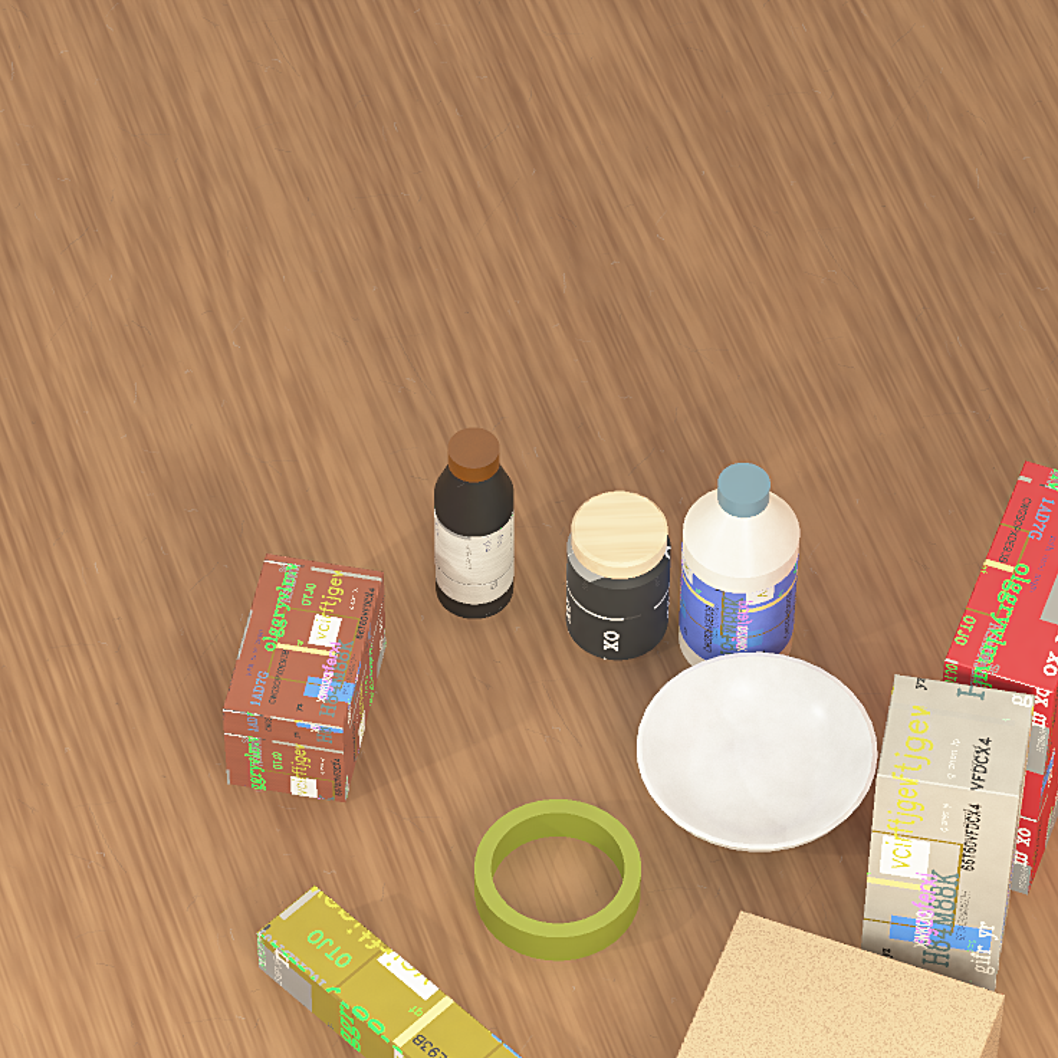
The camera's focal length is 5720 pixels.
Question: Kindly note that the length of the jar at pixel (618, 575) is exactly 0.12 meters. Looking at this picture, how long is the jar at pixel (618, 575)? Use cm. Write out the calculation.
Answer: Real size ≈ 12.0 cm (your figure)
There's nothing to calculate: the length is 12.0 cm.
